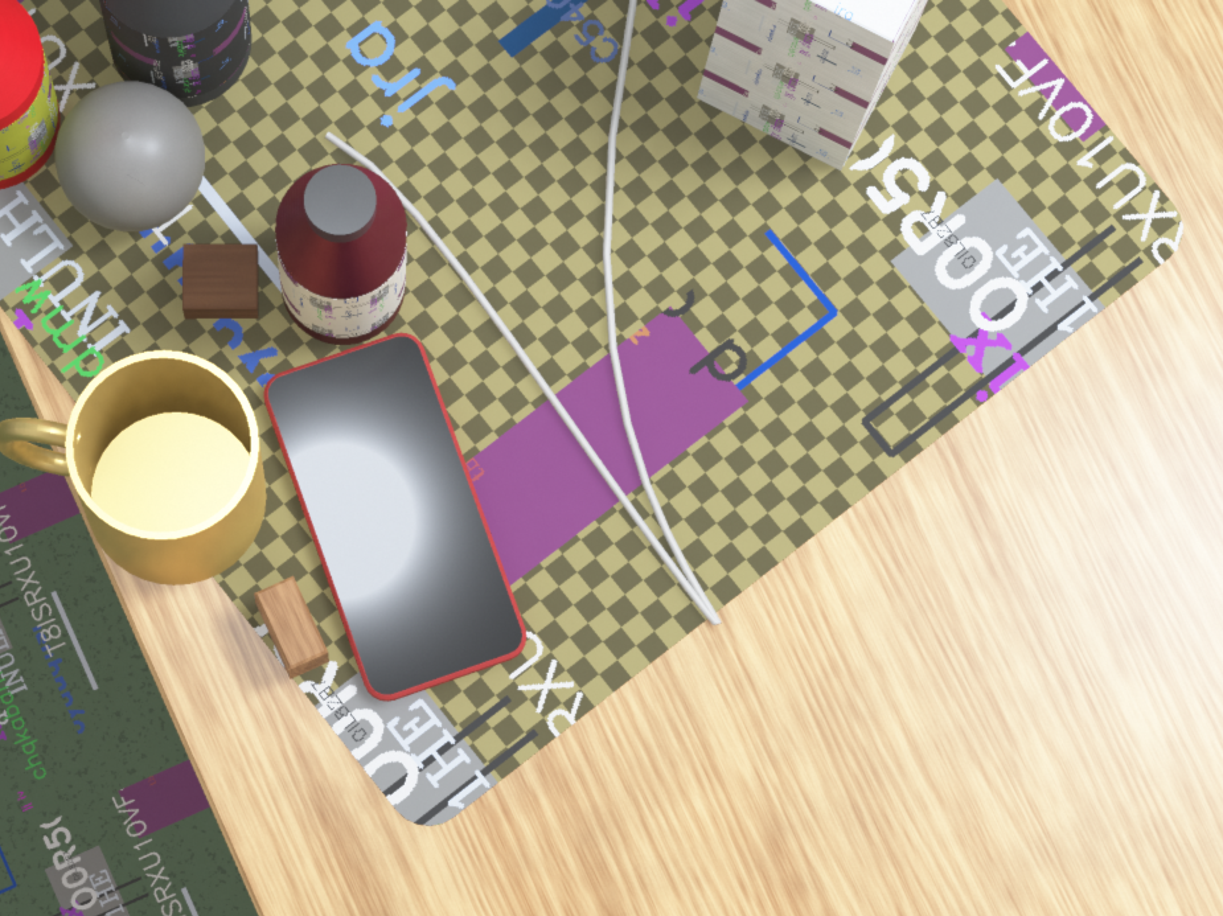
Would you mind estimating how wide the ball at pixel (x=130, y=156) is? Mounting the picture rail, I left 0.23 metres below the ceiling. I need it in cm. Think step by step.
Distance ≈ 174.2 cm
Edges: (54, 155), (204, 155)
Apparent size = 204 − 54 = 150 px
Focal length ≈ 3970 px
Physical size = distance × apparent size ÷ focal length = 174.2 × 150 ÷ 3970 = 6.6 cm
